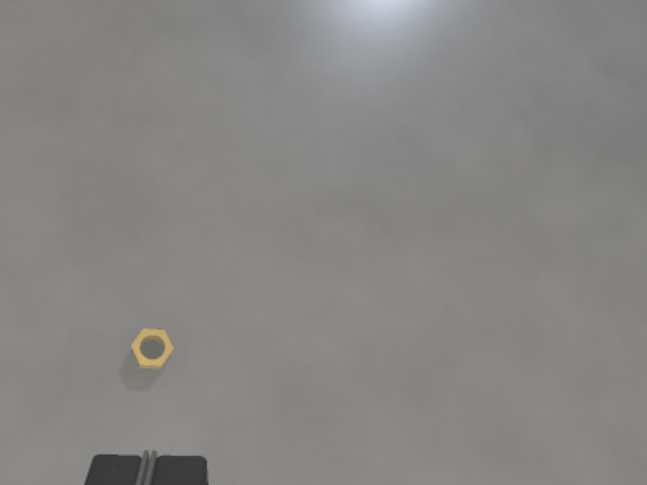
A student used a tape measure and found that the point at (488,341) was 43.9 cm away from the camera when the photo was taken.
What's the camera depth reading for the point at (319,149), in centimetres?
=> 45.4 cm
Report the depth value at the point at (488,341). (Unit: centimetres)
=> 43.9 cm
